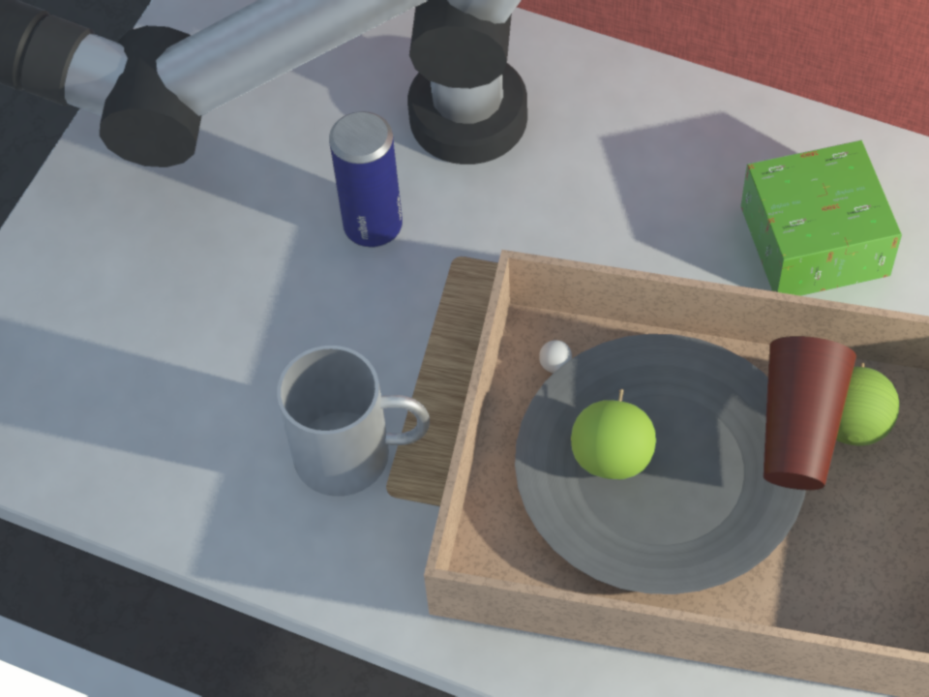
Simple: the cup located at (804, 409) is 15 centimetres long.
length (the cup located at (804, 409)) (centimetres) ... 15
